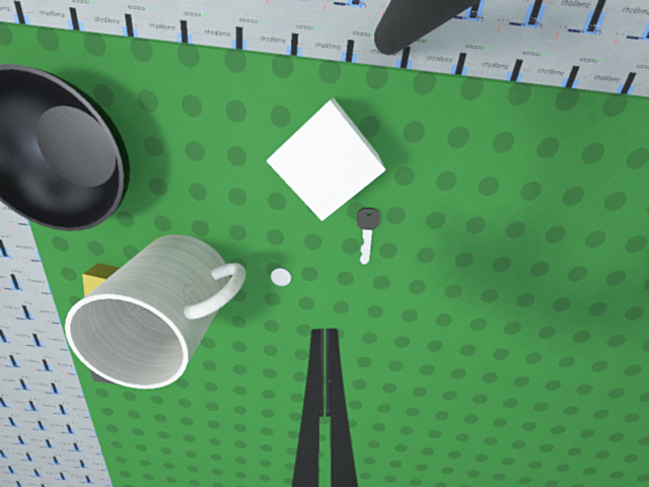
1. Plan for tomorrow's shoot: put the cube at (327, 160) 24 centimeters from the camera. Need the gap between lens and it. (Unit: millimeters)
207
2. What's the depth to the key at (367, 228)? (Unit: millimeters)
280
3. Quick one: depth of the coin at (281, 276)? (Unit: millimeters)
308
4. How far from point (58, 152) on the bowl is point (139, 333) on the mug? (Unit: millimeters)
163
